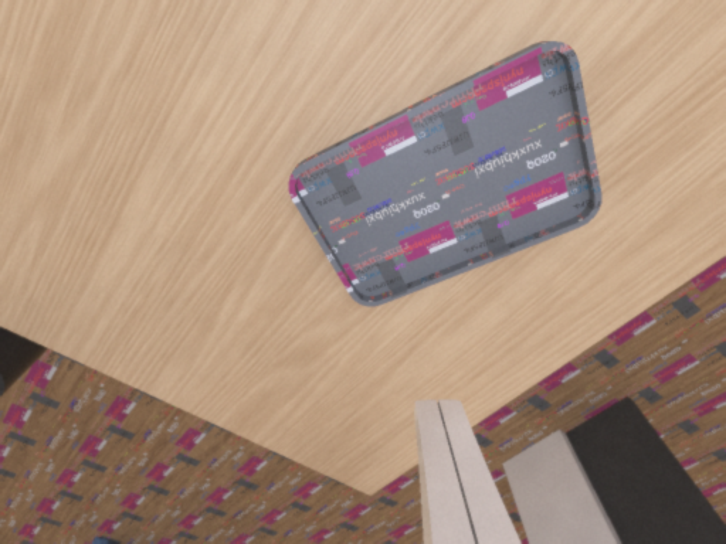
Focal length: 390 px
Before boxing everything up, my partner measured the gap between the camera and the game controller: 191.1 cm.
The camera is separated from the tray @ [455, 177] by 26.4 cm.
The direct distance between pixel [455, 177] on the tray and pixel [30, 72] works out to 26.7 cm.
